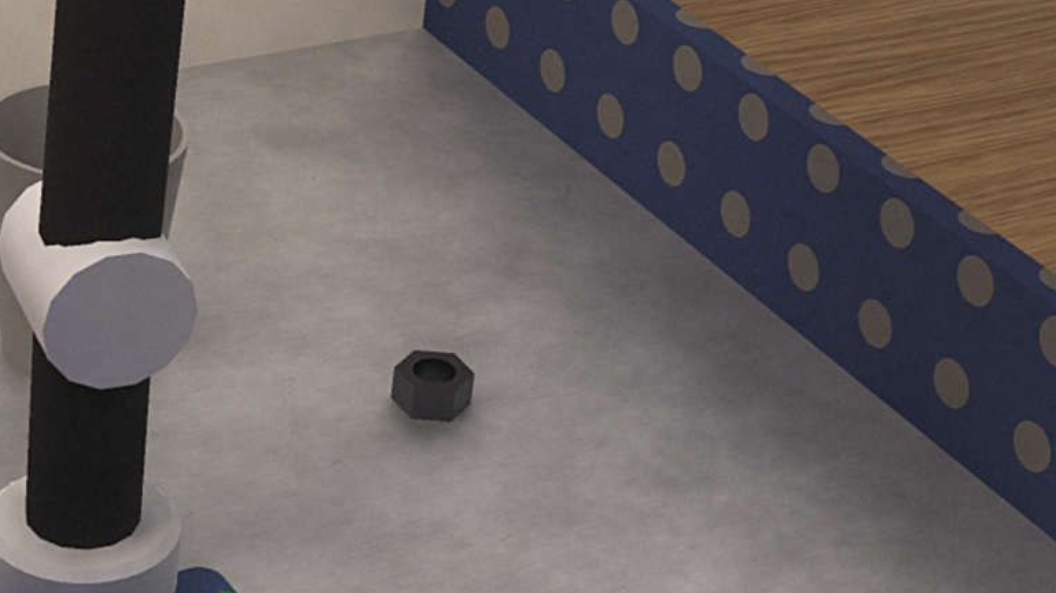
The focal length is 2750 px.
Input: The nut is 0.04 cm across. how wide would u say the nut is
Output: Roughly 0.04 metres. The 0.04 cm figure must have the wrong number or unit.
